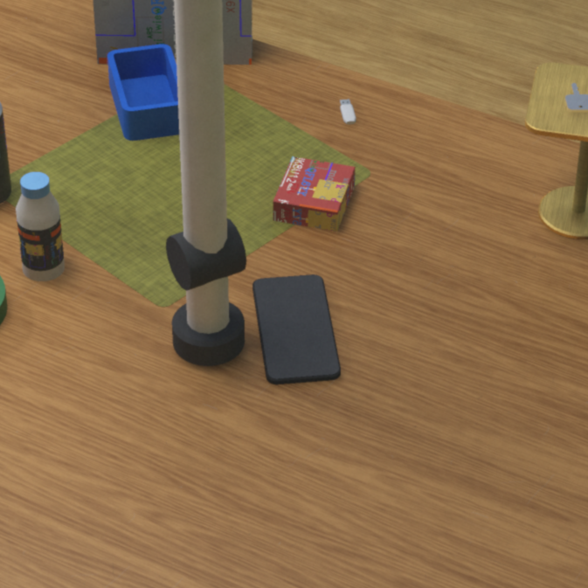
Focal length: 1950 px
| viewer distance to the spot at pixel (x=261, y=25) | 3.61 meters |
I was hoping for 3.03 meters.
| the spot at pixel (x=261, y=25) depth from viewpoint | 3.61 meters |
